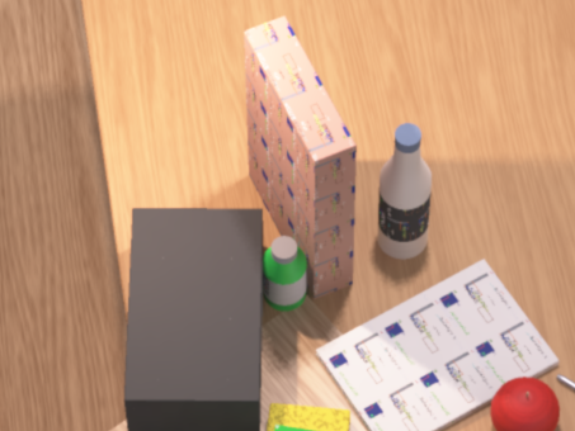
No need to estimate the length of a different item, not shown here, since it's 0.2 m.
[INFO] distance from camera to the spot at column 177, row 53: 3.7 m
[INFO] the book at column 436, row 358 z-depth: 3.5 m
